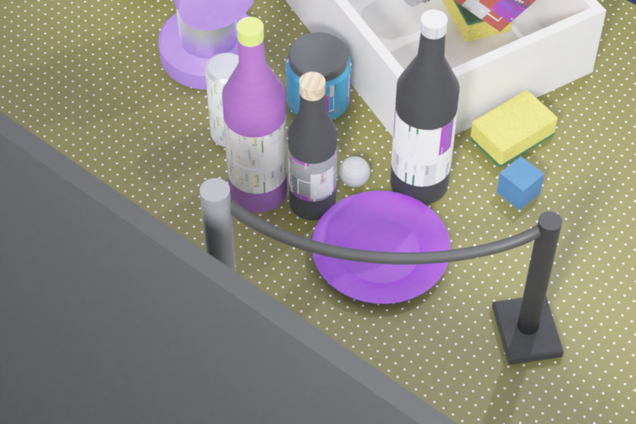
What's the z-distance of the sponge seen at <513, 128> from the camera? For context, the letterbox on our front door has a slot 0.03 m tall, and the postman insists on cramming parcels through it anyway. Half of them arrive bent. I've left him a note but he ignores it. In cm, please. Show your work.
True size ~ 10.3 cm
Edge pixels: (480, 148), (546, 108)
Size in pixels = sqrt((546 - 480)**2 + (148 - 108)**2) = 77 px
Focal length ~ 1480 px
Distance from the camera = focal length * true size / size in pixels = 1480 * 10.3 / 77 = 198.0 cm
